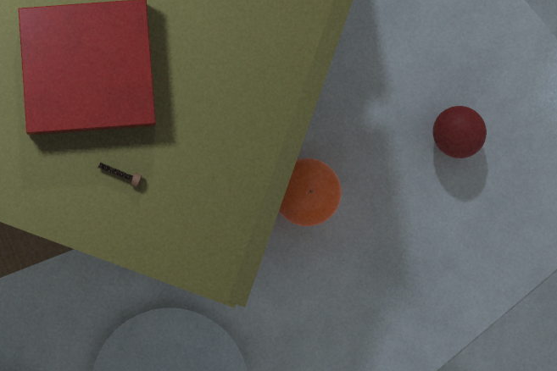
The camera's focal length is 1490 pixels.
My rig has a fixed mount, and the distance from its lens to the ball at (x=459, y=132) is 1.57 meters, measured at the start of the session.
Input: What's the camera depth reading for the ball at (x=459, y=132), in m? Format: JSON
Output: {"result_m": 1.57}
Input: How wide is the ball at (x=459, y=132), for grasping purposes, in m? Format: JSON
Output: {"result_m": 0.06}
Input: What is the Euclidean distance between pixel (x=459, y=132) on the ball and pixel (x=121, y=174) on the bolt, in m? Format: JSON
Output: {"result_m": 0.51}
